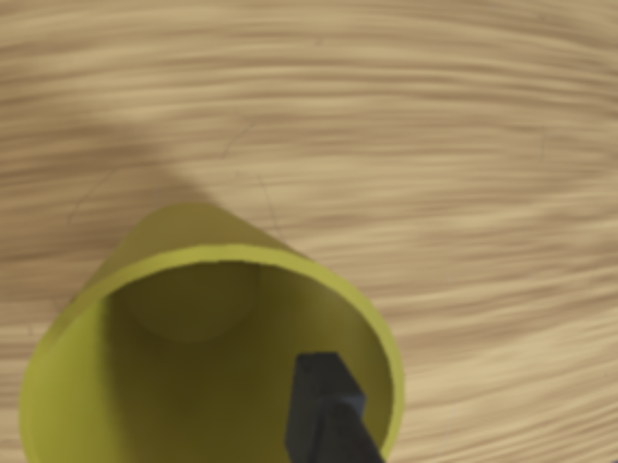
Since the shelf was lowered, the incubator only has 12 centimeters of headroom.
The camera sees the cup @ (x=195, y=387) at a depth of 18.4 centimeters.
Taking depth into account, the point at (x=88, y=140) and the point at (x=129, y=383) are 9.4 centimeters apart.
